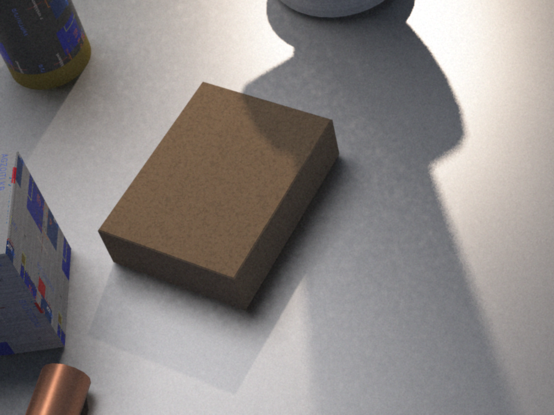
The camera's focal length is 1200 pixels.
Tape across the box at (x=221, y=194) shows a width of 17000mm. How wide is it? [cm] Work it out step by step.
17000mm can't be right, so I'll go by the picture.
Depth ≈ 69.5 cm
Edges: (154, 150), (291, 232)
Size in pixels = √((291 − 154)² + (232 − 150)²) = 160 px
Real size = depth × size in pixels / focal length = 69.5 × 160 / 1200 = 9.3 cm
